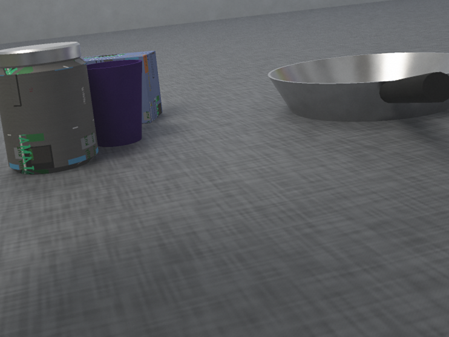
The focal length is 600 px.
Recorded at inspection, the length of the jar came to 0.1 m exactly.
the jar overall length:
0.1 m
